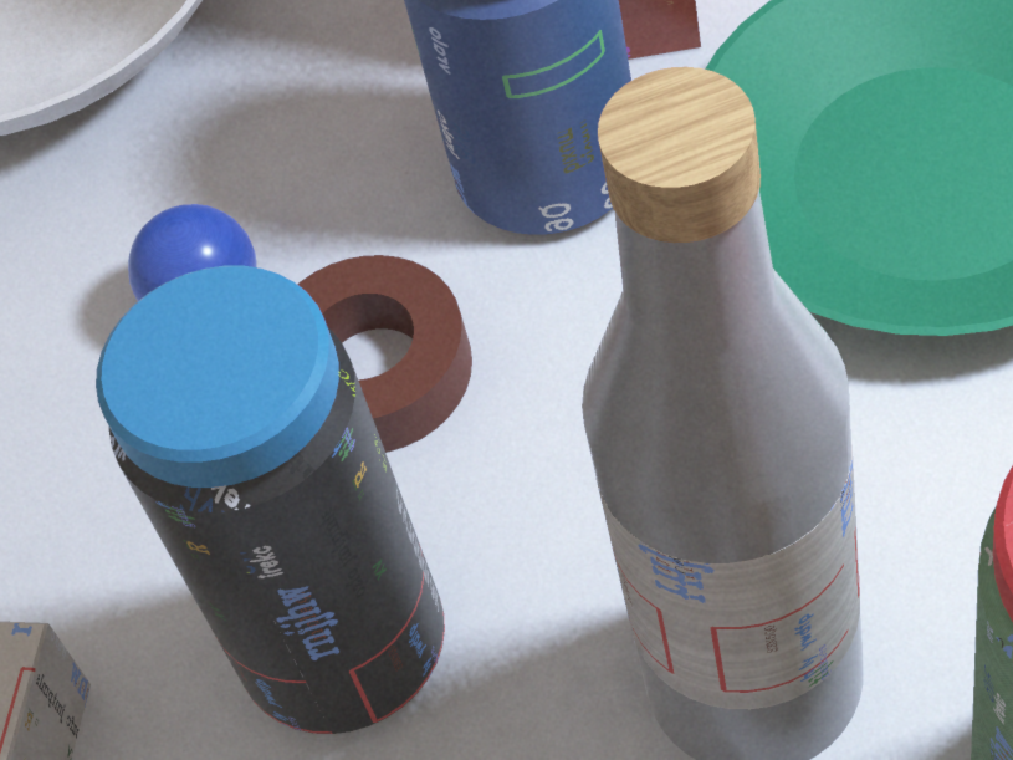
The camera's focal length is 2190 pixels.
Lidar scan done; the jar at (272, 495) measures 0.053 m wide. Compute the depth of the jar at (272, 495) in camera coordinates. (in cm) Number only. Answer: 46.6
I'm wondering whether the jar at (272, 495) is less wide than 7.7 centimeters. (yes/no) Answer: yes
